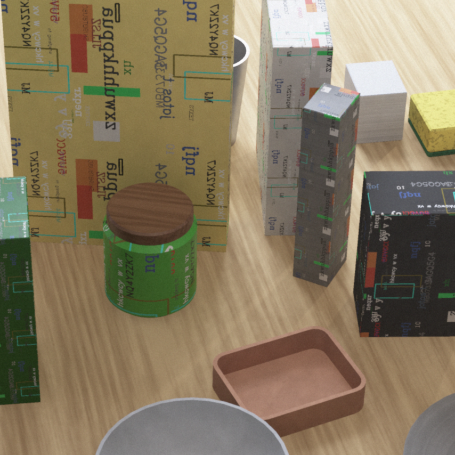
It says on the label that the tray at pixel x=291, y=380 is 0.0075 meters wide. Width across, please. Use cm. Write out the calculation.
0.0075 meters can't be right, so I'll go by the picture.
Distance ≈ 149.3 cm
Edge pixels: (227, 402), (354, 363)
Apparent size = sqrt((354 - 227)^2 + (402 - 363)^2) = 133 px
Focal length ≈ 1660 px
Actual size = distance * apparent size / focal length = 149.3 * 133 / 1660 = 12.0 cm
